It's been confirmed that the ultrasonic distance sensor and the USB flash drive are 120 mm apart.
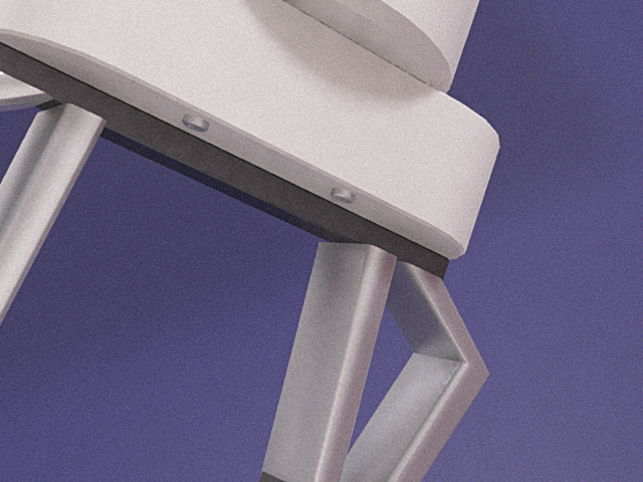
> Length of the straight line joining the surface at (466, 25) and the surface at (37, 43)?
85 mm.
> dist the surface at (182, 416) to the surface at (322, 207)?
1127 mm.
